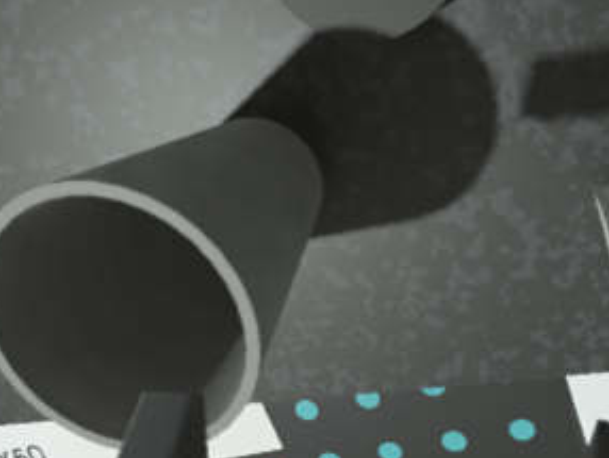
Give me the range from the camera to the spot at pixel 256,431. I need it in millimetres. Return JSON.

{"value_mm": 286}

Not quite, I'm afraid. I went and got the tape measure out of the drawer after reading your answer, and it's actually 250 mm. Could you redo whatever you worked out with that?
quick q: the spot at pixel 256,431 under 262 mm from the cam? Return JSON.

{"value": true}

